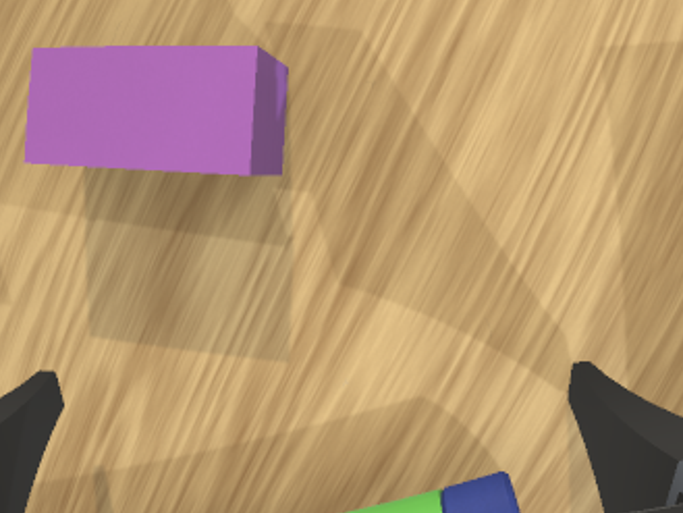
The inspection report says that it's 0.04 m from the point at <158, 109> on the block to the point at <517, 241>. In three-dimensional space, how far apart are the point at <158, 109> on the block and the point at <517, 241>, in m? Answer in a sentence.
It's 0.04 m, as stated.
